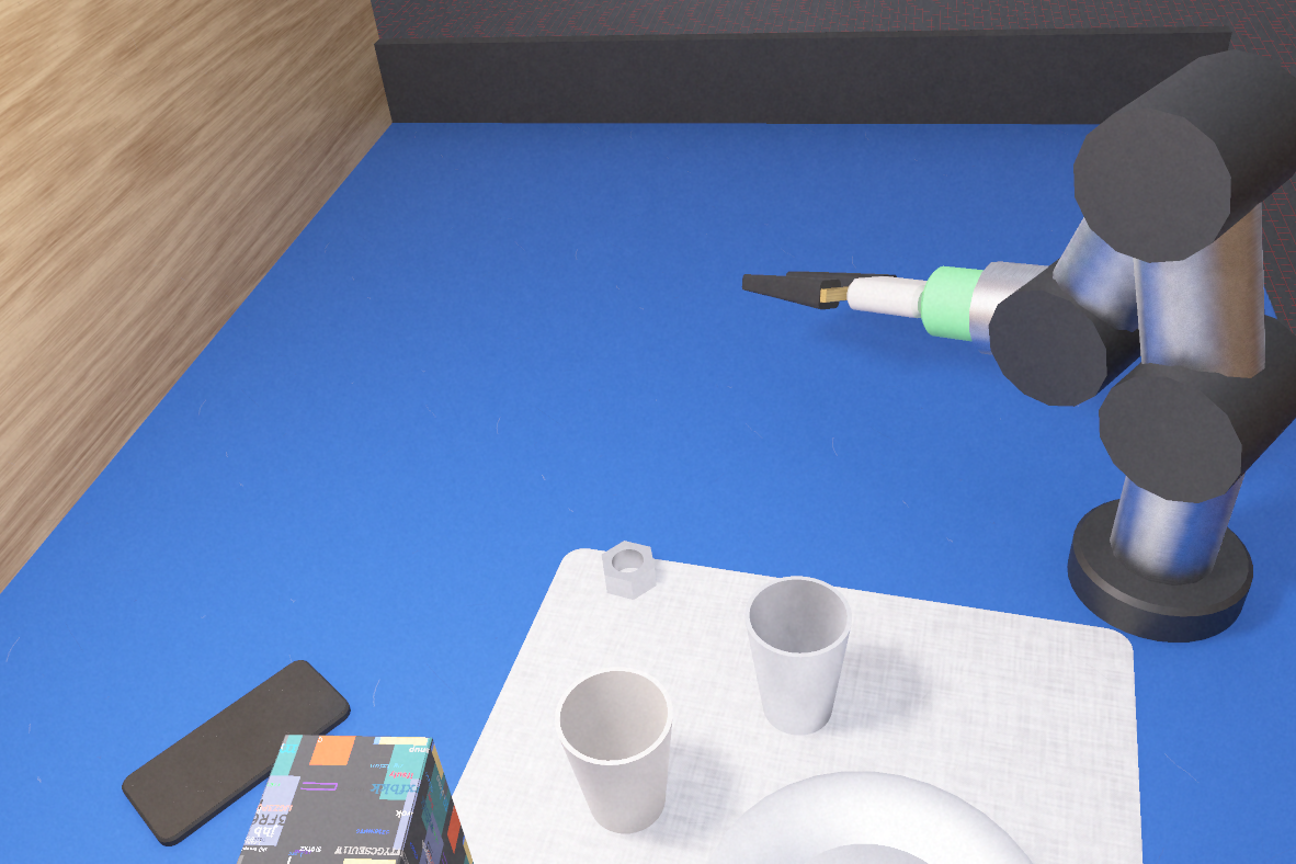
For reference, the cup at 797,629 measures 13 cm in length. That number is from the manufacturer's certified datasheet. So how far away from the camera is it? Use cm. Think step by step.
Physical size = 13.0 cm (from the question)
Edge pixels: (790, 577), (820, 728)
Apparent size = √((820 − 790)² + (728 − 577)²) = 154 px
Focal length ≈ 1130 px
Depth = focal length × physical size ÷ apparent size = 1130 × 13.0 ÷ 154 = 95.4 cm
